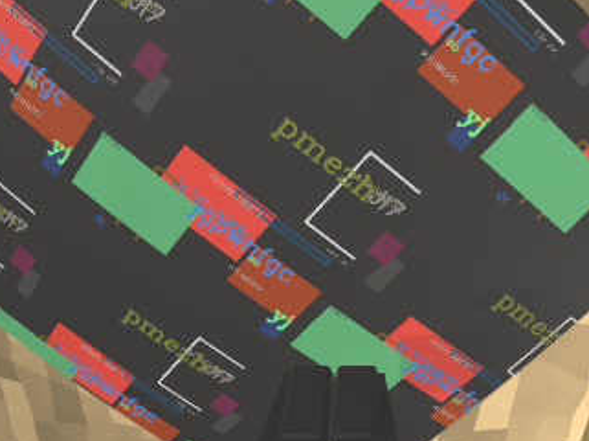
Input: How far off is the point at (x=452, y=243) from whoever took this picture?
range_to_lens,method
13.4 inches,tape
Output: 13.4 inches
